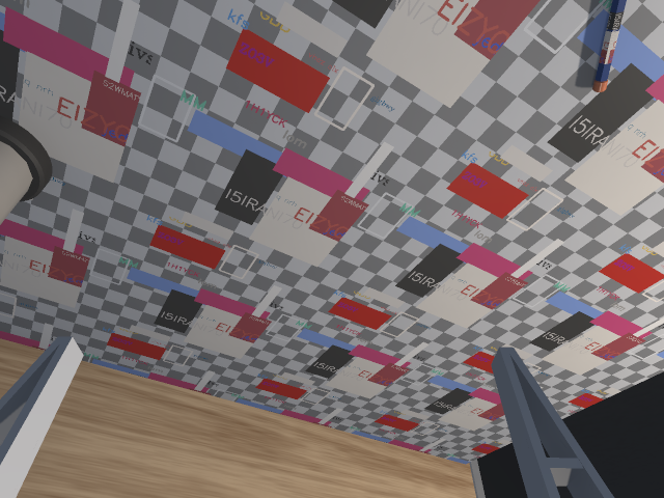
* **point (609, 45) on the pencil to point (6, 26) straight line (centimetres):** 47.4
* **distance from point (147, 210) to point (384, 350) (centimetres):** 38.4
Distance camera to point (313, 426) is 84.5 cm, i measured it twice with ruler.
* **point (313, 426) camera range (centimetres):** 84.5
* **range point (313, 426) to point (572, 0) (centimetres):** 76
